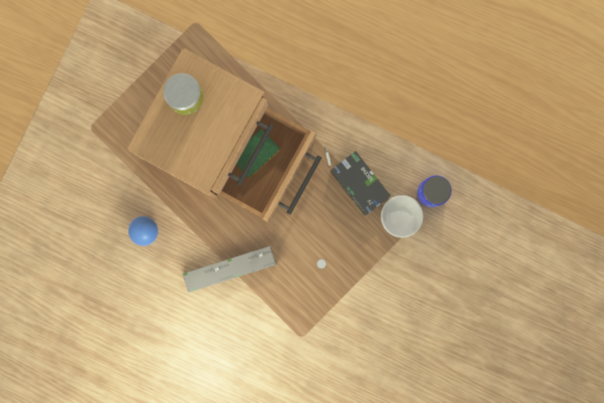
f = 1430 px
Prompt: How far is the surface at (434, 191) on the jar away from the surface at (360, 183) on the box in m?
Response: 0.17 m

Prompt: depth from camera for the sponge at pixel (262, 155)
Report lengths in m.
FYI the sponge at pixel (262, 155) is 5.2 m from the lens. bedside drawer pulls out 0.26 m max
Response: 5.2 m

